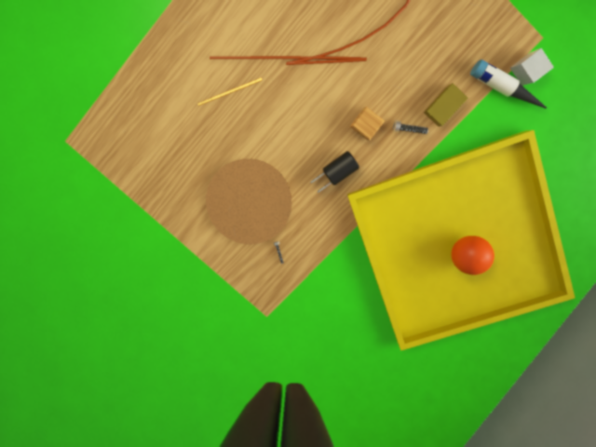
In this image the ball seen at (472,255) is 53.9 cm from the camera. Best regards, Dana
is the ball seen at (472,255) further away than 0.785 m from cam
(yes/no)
No

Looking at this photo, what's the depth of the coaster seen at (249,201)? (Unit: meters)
0.592 m

